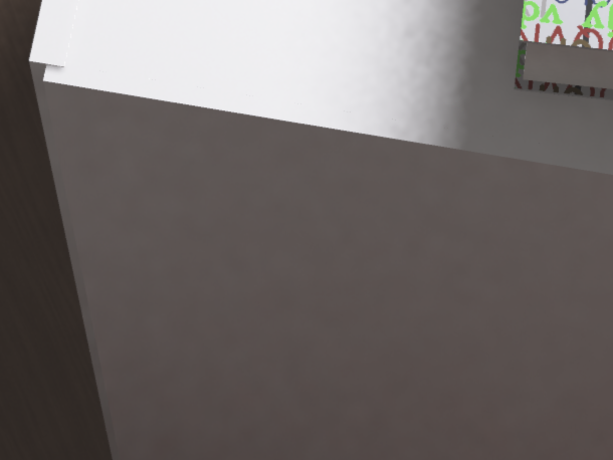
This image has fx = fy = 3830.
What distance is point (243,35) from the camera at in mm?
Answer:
Roughly 767 millimeters from the viewpoint.
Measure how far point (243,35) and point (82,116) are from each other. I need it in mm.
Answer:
Straight line: 39 millimeters.
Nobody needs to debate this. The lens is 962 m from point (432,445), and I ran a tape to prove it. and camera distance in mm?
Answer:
About 962 millimeters, going by the photo. Is 962 m a typo?
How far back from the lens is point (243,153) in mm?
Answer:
783 millimeters or so.
